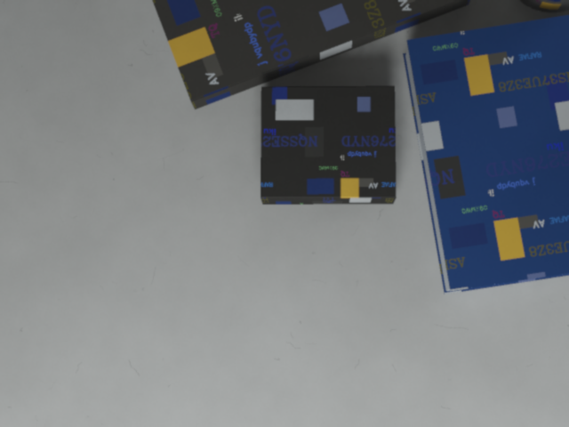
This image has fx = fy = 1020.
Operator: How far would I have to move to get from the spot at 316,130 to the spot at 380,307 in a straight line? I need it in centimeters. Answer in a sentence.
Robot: The segment joining the spot at 316,130 and the spot at 380,307 has a length of 12.7 cm.
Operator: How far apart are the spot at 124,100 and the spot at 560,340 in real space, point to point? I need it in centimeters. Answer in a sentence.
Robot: Measured in 3D, the distance from the spot at 124,100 to the spot at 560,340 is 34.2 cm.
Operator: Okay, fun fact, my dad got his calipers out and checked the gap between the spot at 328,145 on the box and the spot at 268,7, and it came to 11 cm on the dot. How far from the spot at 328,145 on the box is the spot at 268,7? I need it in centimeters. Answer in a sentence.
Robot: The segment joining the spot at 328,145 on the box and the spot at 268,7 has a length of 11 cm.
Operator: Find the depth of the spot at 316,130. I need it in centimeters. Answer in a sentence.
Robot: The camera sees the spot at 316,130 at a depth of 70.4 cm.
